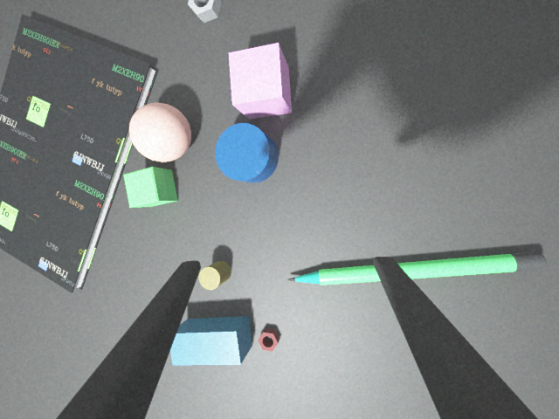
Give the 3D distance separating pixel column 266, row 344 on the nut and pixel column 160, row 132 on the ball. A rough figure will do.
16 cm
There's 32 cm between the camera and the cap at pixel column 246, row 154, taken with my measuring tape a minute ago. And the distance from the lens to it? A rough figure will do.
That's 32 cm.
